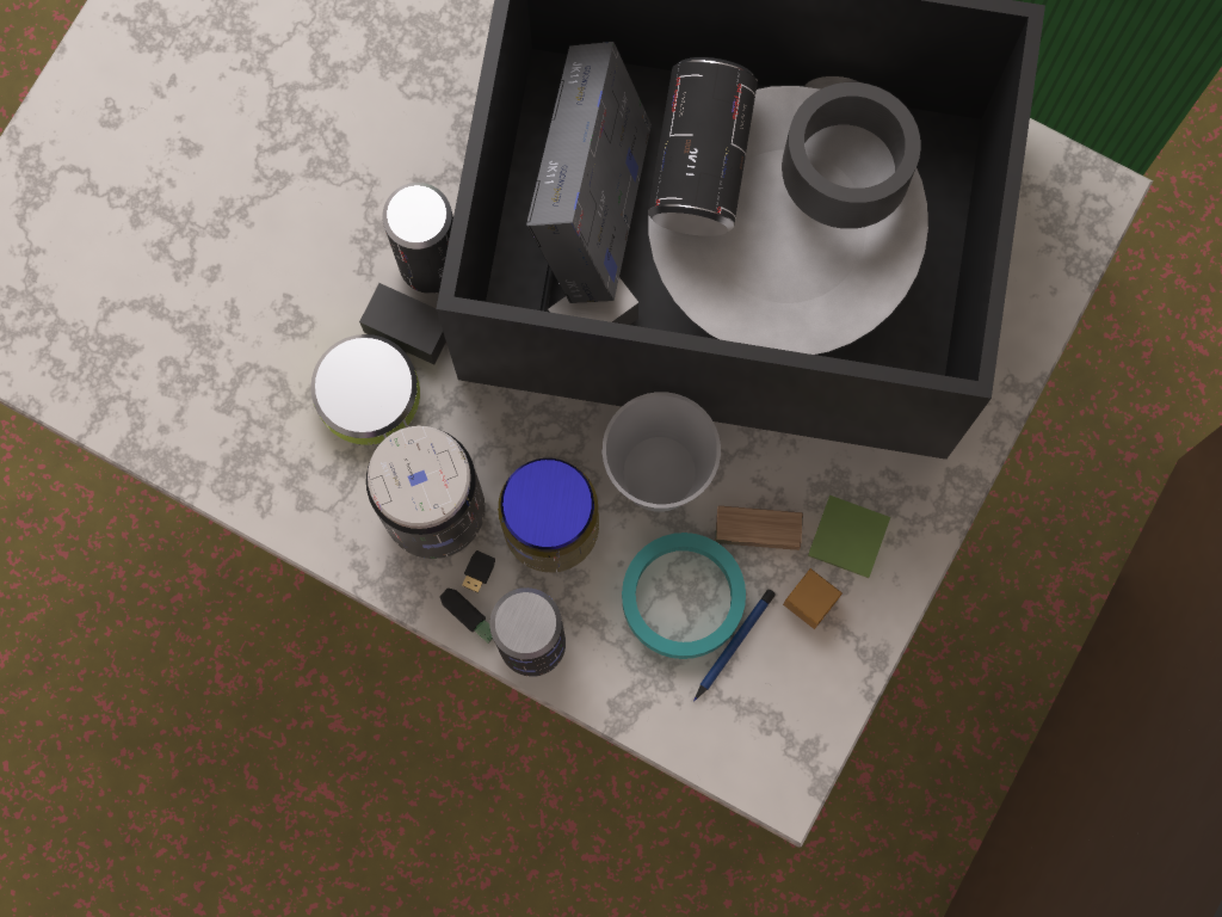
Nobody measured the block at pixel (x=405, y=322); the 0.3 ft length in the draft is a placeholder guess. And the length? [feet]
0.2 ft

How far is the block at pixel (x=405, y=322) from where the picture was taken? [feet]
5.8 ft

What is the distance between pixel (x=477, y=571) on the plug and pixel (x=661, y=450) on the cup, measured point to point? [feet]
0.6 ft

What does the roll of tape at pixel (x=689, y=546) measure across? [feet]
0.3 ft

